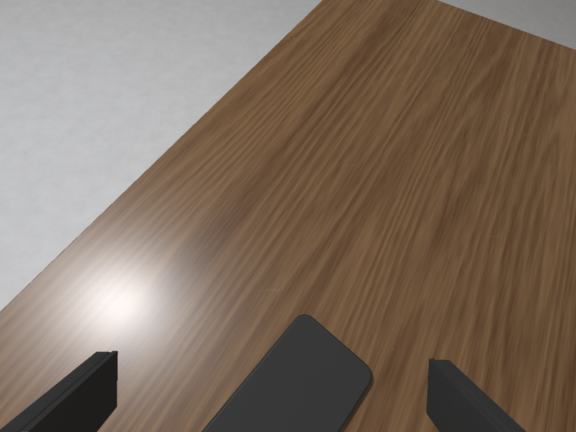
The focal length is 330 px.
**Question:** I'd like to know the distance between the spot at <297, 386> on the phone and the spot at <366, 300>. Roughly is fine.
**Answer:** 9 cm

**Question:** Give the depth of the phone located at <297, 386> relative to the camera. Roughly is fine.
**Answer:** 24 cm

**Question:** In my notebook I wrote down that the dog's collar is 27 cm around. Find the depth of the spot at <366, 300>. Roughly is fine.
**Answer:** 28 cm

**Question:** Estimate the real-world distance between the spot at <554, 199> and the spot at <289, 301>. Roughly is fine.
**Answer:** 30 cm

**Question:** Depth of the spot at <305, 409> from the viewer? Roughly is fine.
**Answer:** 23 cm

